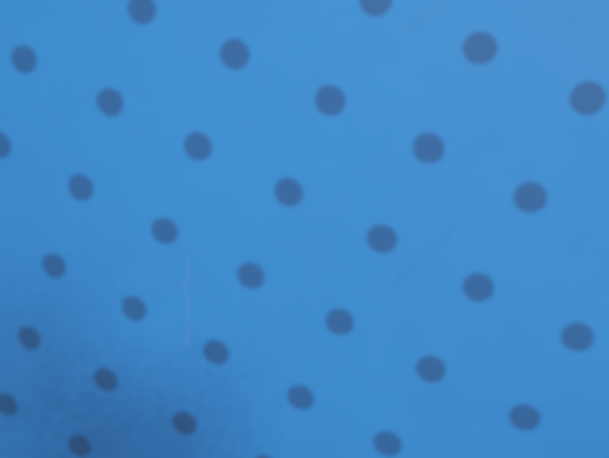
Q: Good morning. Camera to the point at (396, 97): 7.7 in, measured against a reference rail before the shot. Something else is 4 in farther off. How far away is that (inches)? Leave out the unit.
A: 11.7
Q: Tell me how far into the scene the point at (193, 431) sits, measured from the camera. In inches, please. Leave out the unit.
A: 9.2
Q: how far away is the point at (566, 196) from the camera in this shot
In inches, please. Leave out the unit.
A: 7.6
